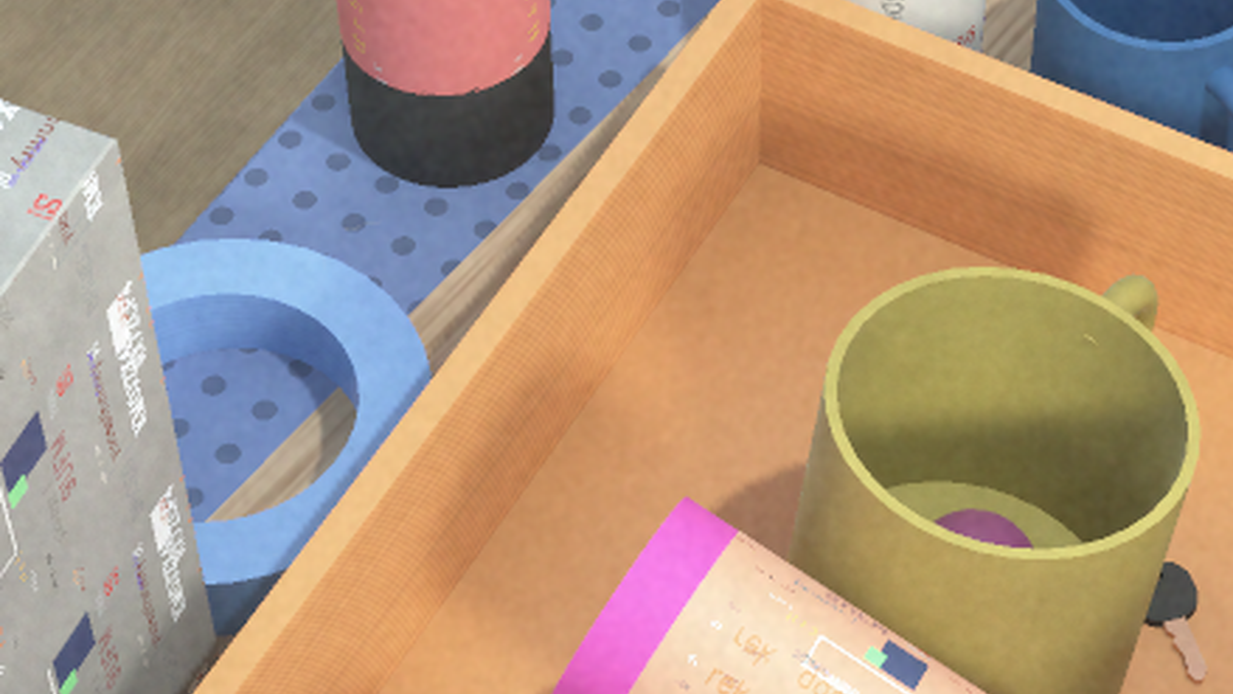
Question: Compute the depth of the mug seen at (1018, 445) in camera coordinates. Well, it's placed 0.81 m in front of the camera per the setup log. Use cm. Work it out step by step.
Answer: Distance = 81.0 cm, as given
Answer: 81.0 cm
